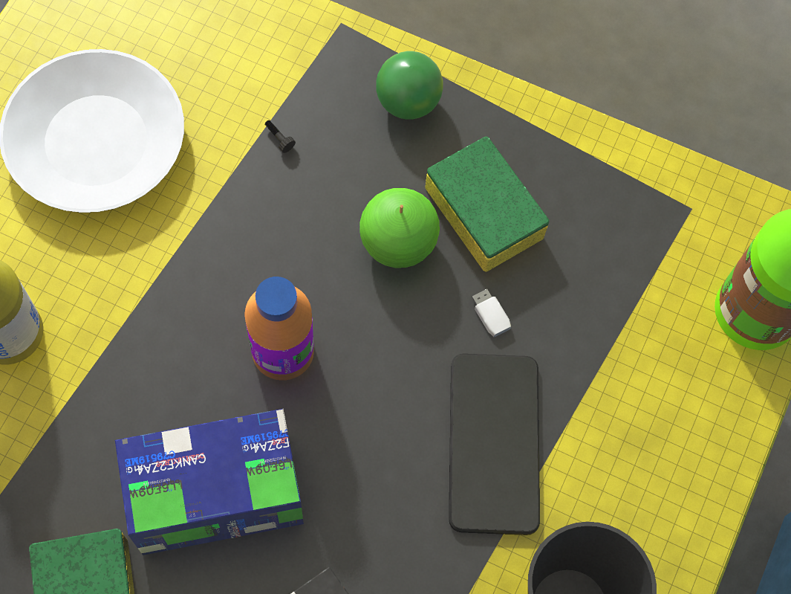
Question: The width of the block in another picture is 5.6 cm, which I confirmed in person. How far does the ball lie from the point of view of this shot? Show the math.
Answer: Physical size ≈ 5.6 cm
Opposite edges: (376, 85), (443, 85)
Size in the image = 443 - 376 = 67 px
Focal length ≈ 1320 px
Depth = focal length · physical size / size in the image = 1320 · 5.6 / 67 = 110.3 cm
